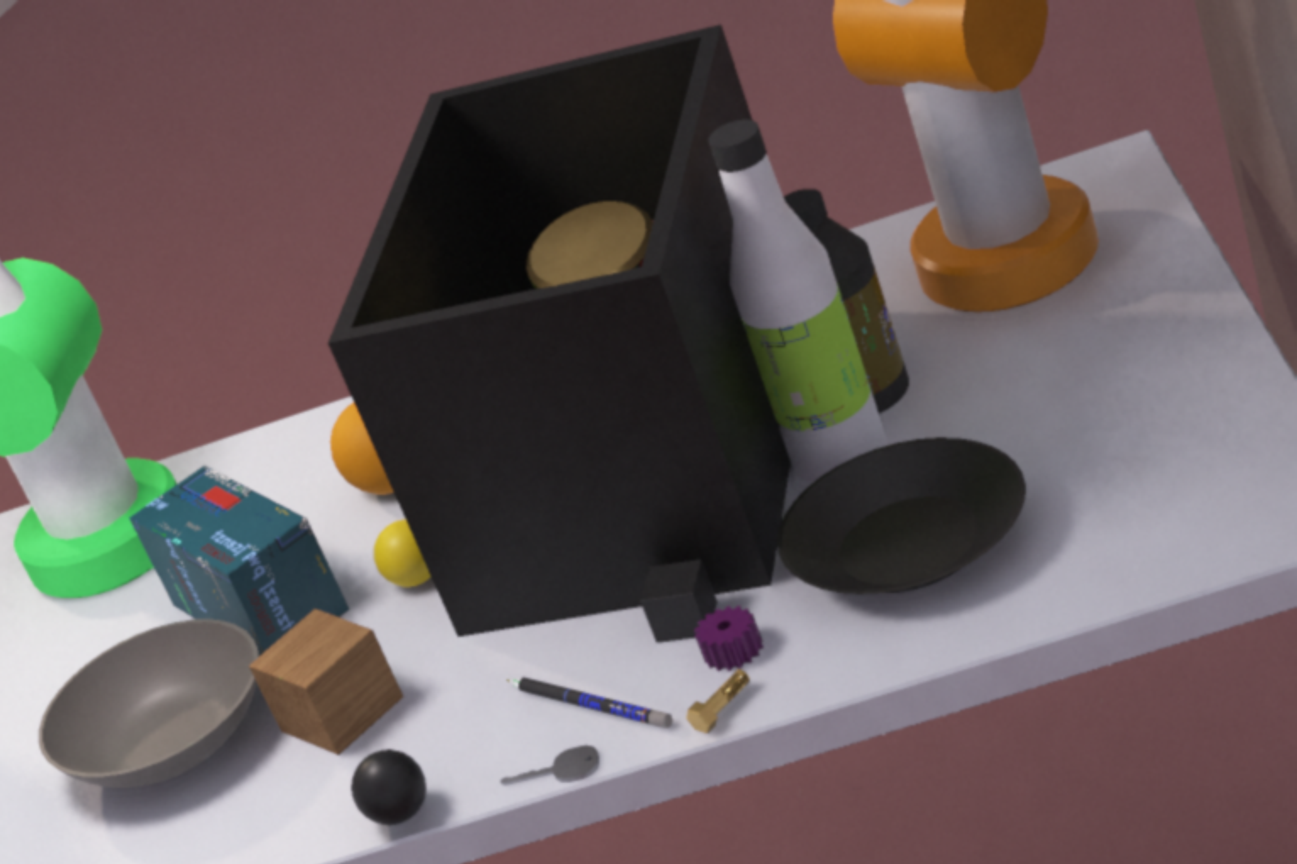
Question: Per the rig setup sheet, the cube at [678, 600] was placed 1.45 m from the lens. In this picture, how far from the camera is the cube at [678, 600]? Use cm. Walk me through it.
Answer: Depth ~ 145.0 cm (from the question)
No estimate is needed, so the answer is 145.0 cm.
